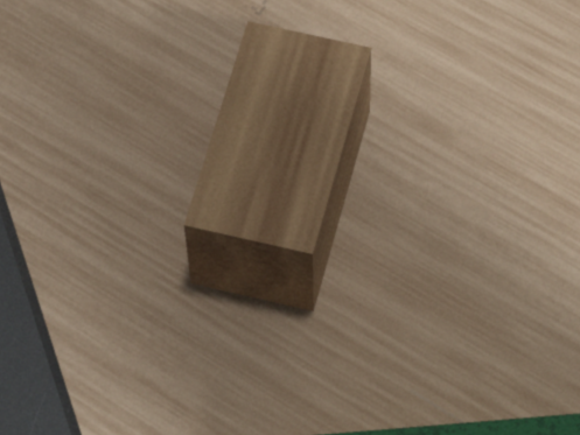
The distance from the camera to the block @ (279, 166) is 51.6 centimeters.
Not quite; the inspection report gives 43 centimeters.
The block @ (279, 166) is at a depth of 43 centimeters.
